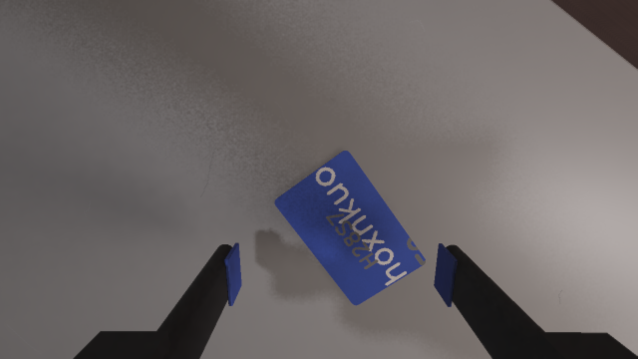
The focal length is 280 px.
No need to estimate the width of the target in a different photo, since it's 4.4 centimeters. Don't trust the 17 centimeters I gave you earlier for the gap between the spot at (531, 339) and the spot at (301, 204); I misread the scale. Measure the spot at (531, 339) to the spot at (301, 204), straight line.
About 11.7 centimeters apart.

